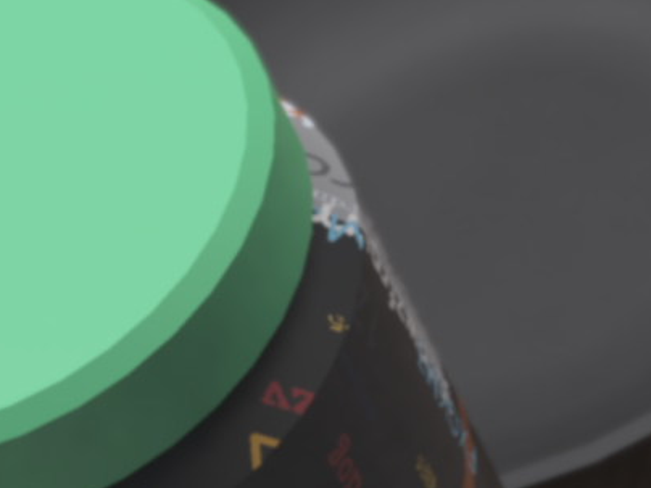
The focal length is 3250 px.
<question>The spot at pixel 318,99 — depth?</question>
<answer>50.1 cm.</answer>
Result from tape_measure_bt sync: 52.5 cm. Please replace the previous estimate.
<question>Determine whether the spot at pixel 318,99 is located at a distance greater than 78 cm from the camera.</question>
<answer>No.</answer>
